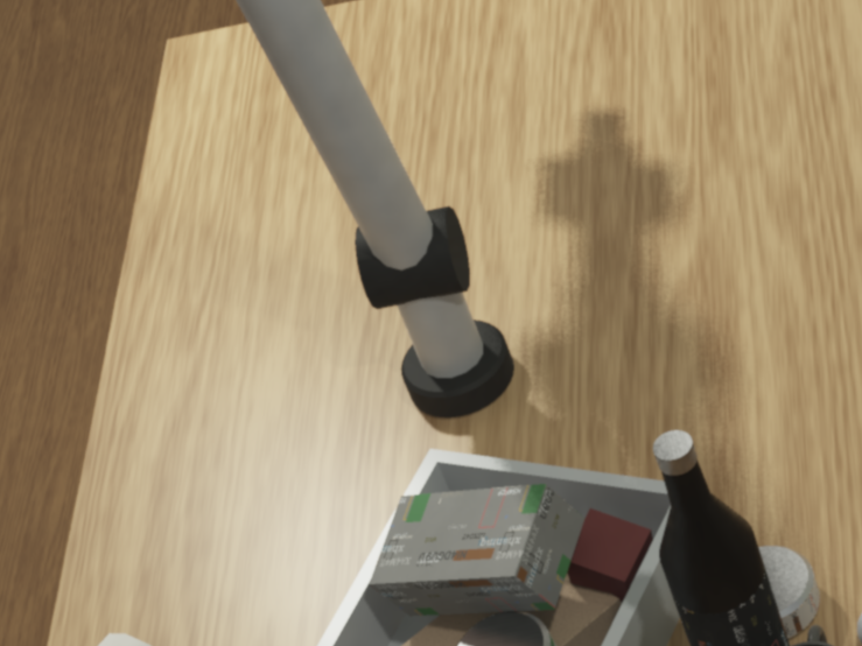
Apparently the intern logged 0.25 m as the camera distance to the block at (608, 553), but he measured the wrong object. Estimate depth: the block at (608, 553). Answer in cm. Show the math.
Actual size: about 5.6 cm
Edge pixels: (576, 544), (639, 566)
Size in pixels = sqrt((639 - 576)^2 + (566 - 544)^2) = 67 px
Focal length: about 2750 px
Depth = focal length * actual size / size in pixels = 2750 * 5.6 / 67 = 229.9 cm
